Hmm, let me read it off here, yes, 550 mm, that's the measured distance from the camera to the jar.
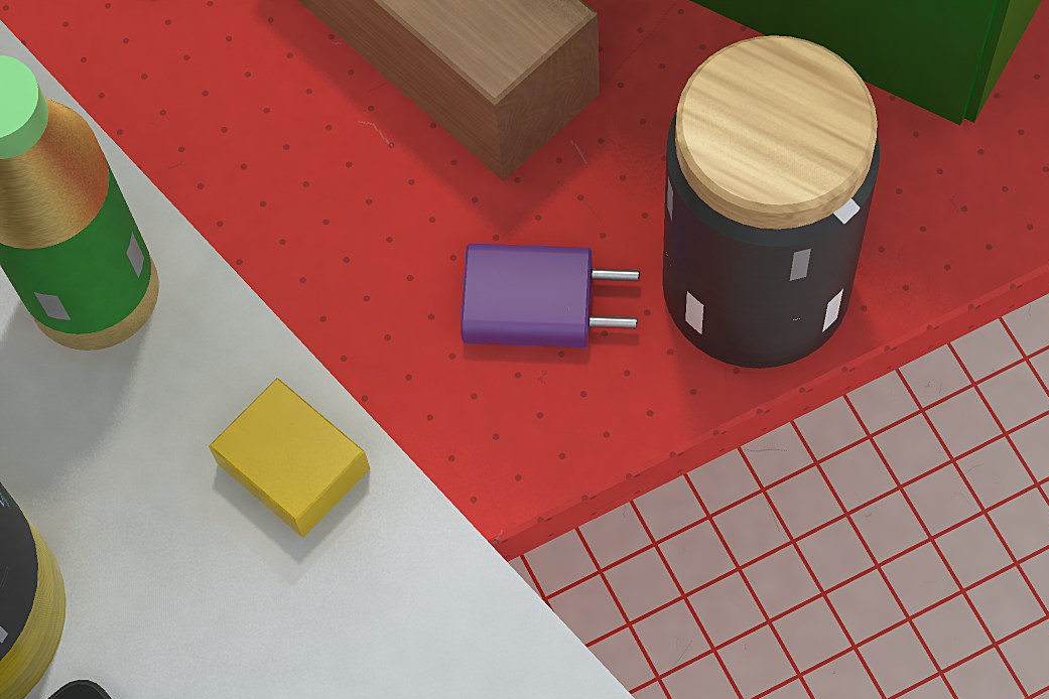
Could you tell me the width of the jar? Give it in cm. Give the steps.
Distance = 55.0 cm (from the question)
Edge pixels: (665, 198), (870, 205)
Span in pixels = sqrt((870 - 665)^2 + (205 - 198)^2) = 205 px
Focal length ≈ 2250 px
Actual span = distance * span in pixels / focal length = 55.0 * 205 / 2250 = 5.0 cm
